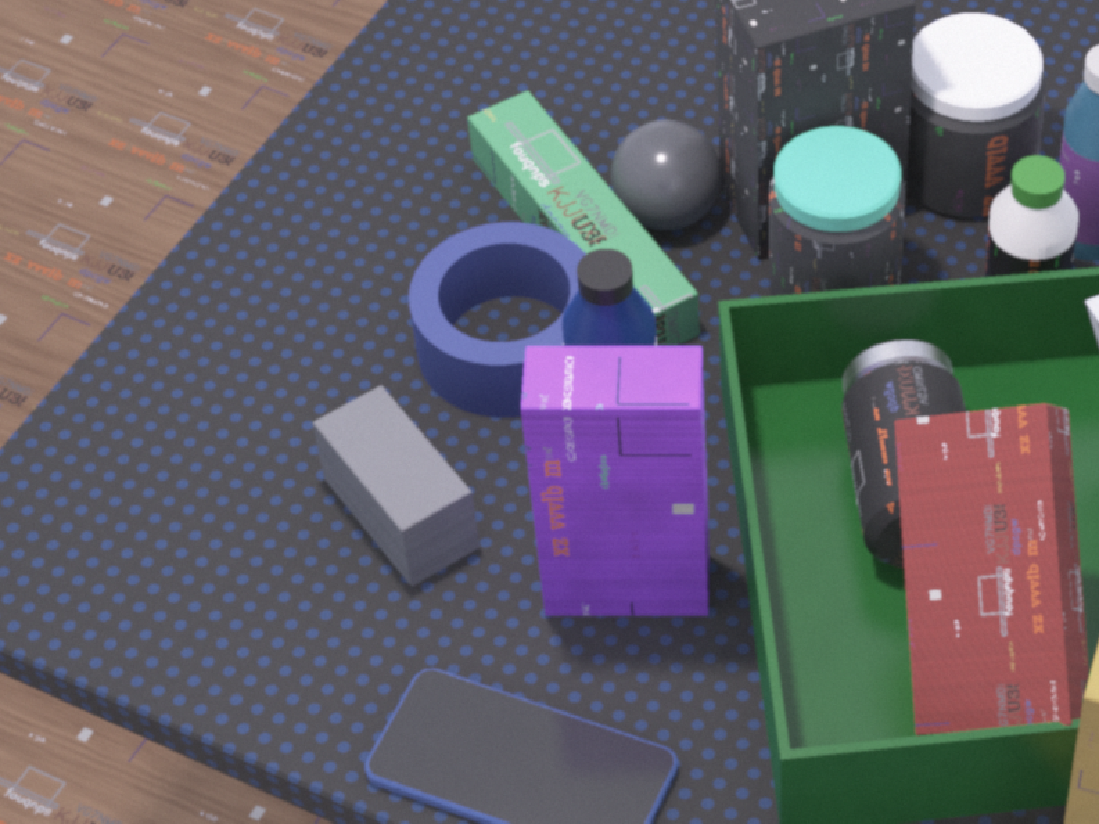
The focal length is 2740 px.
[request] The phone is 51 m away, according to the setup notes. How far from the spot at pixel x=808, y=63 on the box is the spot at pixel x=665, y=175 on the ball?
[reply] Approximately 0.13 m
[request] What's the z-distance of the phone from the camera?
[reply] 51 m can't be right. It looks like about 1.42 m.
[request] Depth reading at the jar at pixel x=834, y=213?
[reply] Approximately 1.54 m
